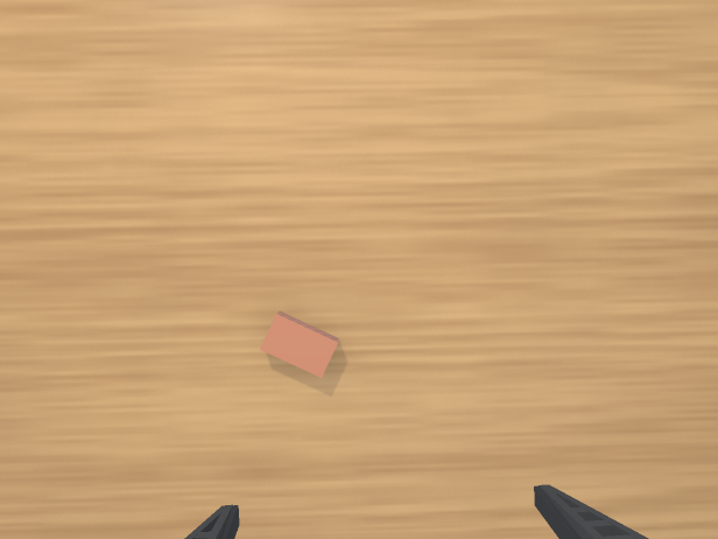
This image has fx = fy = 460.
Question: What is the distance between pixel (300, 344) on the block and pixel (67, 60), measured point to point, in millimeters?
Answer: 161 millimetres

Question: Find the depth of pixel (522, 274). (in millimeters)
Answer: 211 millimetres

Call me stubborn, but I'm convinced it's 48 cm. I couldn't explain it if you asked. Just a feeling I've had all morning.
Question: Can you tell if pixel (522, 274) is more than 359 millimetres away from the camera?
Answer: no

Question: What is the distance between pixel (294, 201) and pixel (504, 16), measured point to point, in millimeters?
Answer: 123 millimetres

